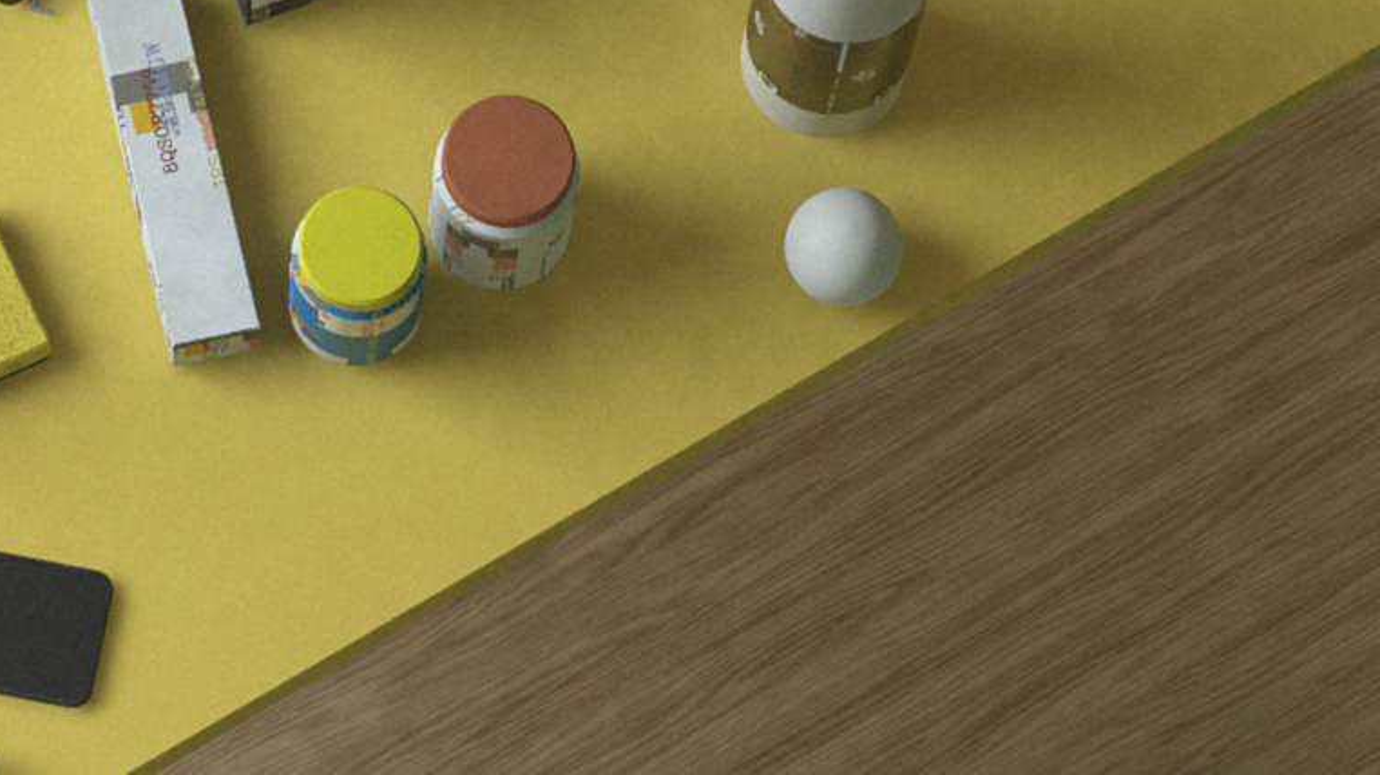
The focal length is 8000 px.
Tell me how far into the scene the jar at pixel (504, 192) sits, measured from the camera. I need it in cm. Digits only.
411
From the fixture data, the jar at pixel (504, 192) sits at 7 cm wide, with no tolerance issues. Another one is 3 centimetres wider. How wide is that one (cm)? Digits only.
10
